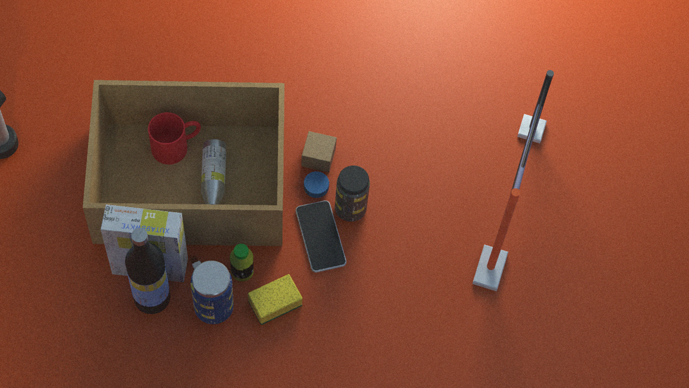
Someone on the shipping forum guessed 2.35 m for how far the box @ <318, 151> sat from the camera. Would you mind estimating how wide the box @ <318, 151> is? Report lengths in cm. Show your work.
Distance: about 300.4 cm
Endpoints: (304, 148), (333, 155)
Size in pixels = sqrt((333 - 304)^2 + (155 - 148)^2) = 30 px
Focal length: about 1390 px
Physical size = distance * size in pixels / focal length = 300.4 * 30 / 1390 = 6.5 cm
